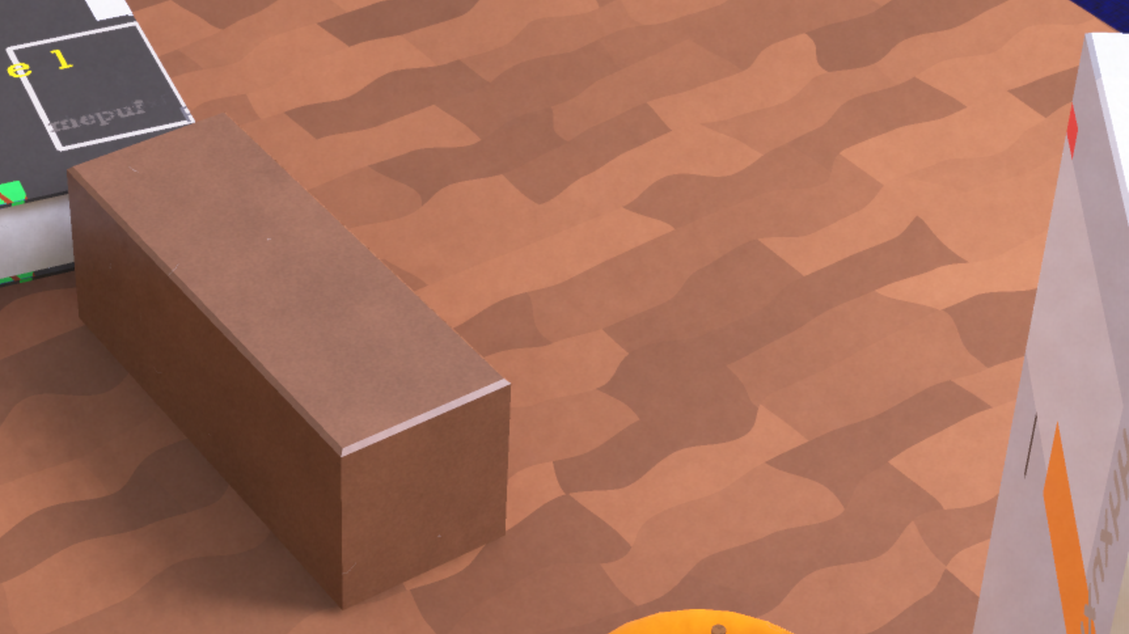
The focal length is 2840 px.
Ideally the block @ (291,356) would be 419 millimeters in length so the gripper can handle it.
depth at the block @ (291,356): 576 millimeters
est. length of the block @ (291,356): 121 millimeters
